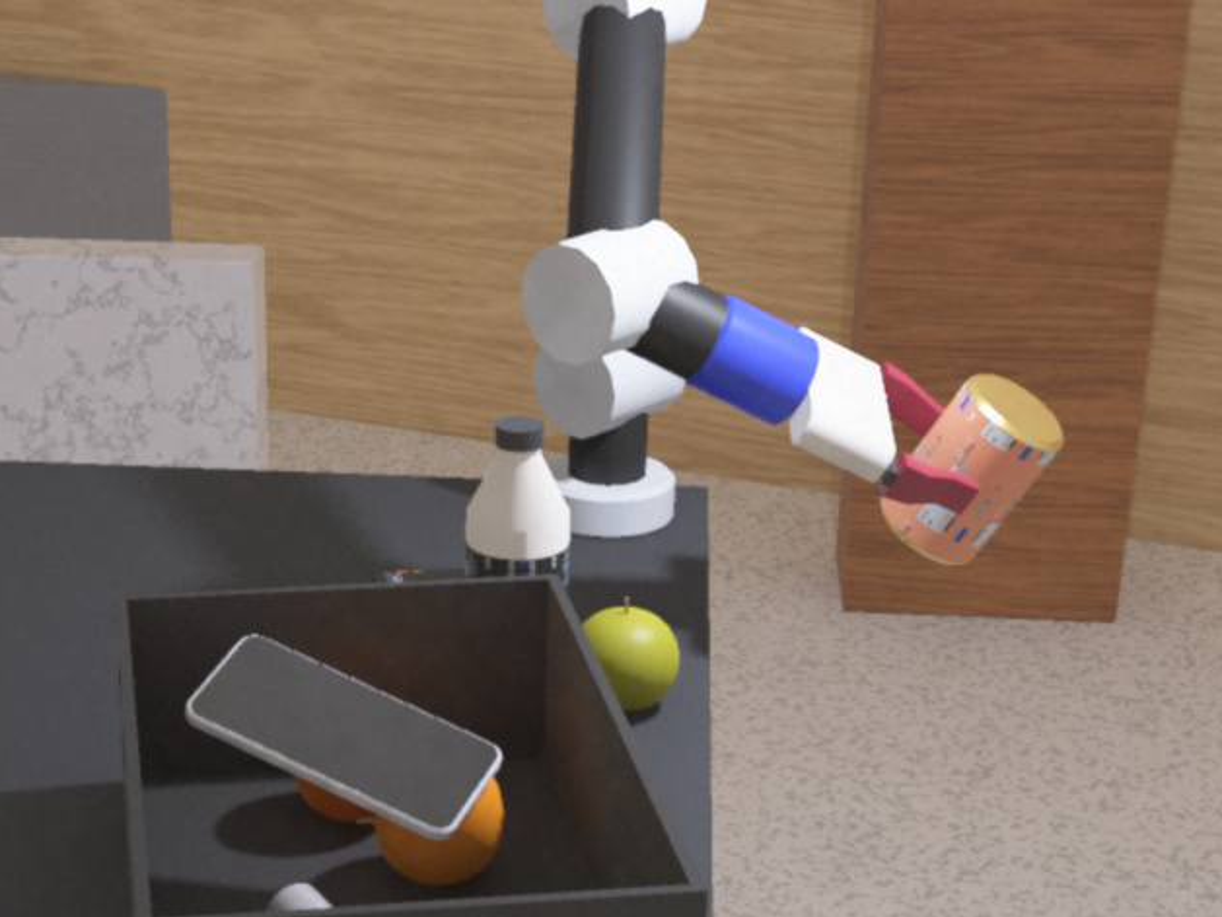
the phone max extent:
0.16 meters
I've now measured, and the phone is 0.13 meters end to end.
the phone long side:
0.13 meters
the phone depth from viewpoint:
1.14 meters
